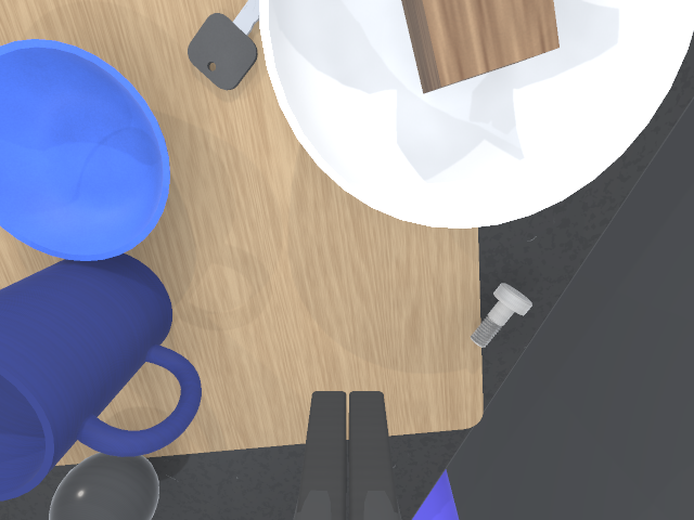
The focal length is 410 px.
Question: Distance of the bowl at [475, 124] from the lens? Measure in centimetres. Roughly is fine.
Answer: 19 cm.

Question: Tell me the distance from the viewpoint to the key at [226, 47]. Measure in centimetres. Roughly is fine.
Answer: 19 cm.

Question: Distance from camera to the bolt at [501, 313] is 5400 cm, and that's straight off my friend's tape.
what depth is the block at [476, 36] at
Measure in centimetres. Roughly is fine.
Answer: 14 cm.

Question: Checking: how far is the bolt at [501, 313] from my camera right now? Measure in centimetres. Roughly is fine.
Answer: It looks closer to 21 cm, so I'd double-check that 5400 cm.

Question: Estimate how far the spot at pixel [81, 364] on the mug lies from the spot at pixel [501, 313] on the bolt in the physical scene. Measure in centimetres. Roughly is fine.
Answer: 19 cm.

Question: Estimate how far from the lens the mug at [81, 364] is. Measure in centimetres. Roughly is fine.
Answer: 16 cm.

